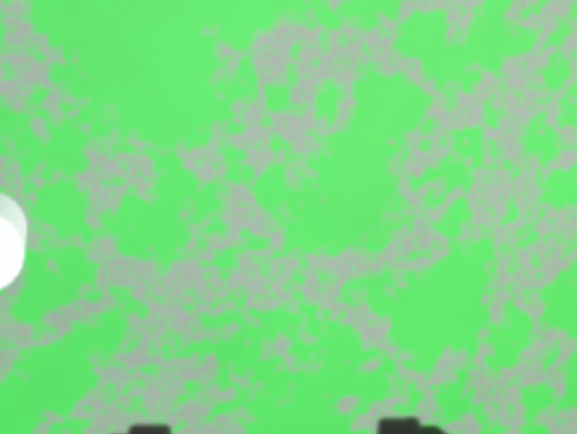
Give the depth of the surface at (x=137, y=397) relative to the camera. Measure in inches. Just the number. 14.3
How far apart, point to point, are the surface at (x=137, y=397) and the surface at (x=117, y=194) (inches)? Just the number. 3.8
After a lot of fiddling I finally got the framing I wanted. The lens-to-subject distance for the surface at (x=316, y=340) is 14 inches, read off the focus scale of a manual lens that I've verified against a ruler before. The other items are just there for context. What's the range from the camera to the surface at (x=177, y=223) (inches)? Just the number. 12.8
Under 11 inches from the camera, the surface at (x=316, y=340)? No
